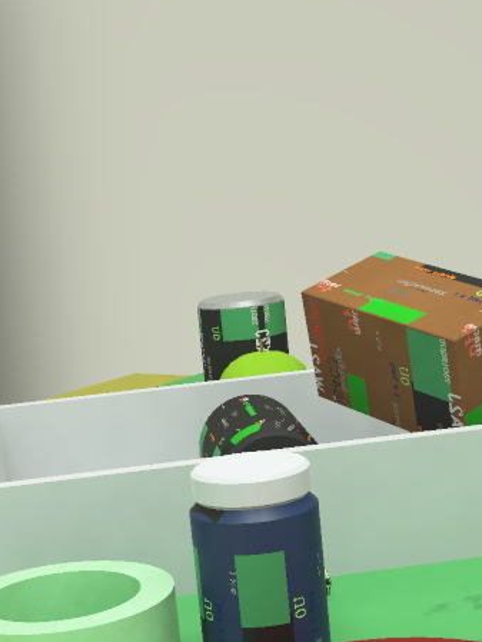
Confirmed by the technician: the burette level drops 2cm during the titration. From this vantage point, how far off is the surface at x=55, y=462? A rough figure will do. 108cm
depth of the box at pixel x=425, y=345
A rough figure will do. 89cm
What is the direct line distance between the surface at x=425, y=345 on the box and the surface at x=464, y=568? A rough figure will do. 13cm
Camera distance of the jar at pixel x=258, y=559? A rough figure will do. 68cm
